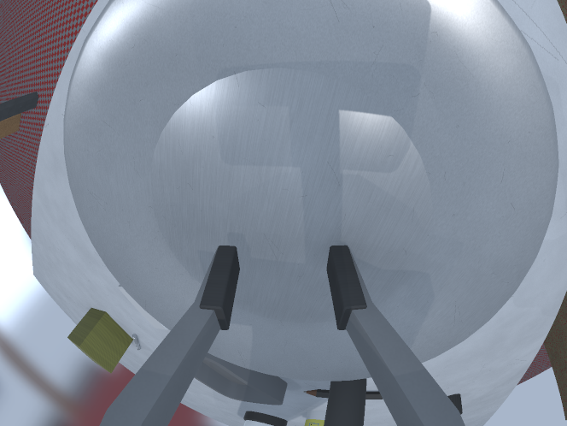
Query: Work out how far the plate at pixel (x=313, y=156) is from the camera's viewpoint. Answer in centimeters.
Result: Somewhere near 8.3 centimeters.
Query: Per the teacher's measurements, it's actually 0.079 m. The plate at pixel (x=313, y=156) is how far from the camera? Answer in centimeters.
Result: It's 7.9 centimeters away.
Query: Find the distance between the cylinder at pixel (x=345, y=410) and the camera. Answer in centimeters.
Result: It's 10.9 centimeters away.
